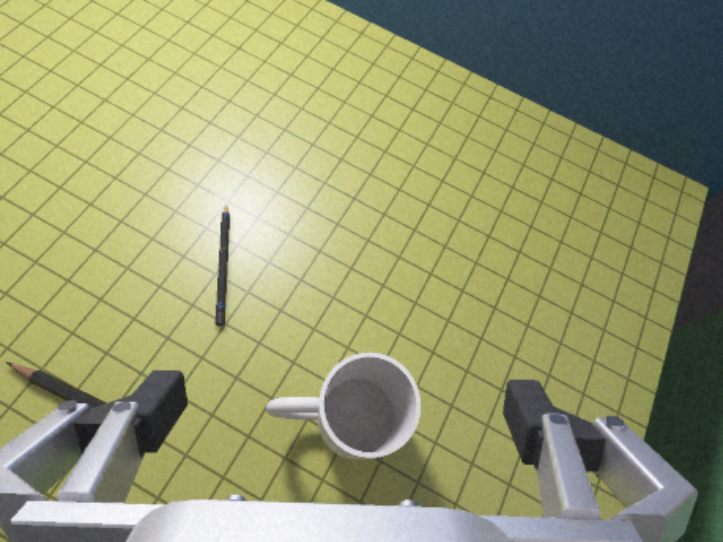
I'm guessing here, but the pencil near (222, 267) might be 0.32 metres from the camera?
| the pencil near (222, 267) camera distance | 0.407 metres. |
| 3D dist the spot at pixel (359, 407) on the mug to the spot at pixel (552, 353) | 0.183 metres. |
